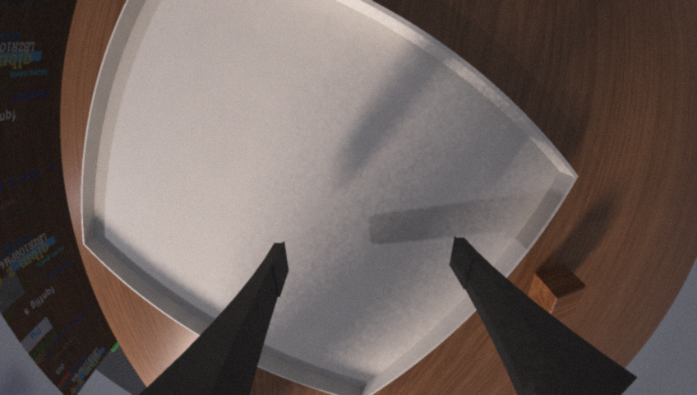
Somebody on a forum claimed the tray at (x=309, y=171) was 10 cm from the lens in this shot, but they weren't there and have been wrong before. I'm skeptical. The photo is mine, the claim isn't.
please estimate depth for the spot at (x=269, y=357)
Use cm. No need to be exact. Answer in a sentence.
It's roughly 18 cm from the lens.
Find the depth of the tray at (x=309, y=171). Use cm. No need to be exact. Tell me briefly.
Maybe 13 cm.
